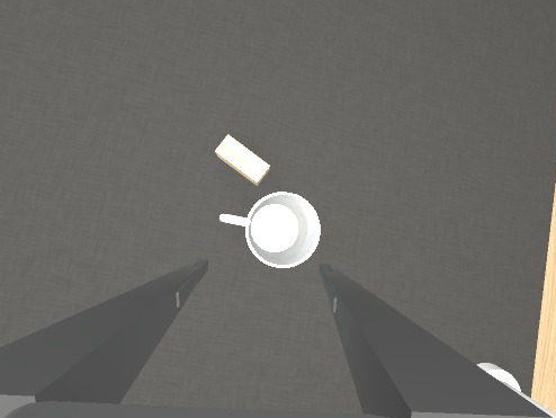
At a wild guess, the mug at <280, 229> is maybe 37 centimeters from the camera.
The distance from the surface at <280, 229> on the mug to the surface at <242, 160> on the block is 12 centimeters.
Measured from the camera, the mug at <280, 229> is 34 centimeters away.
